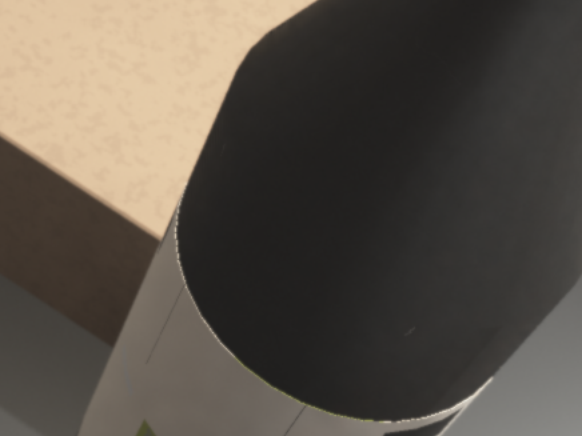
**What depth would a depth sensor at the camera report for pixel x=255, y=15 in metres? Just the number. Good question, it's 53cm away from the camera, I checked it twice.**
0.53

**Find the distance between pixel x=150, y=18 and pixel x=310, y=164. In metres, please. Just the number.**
0.249

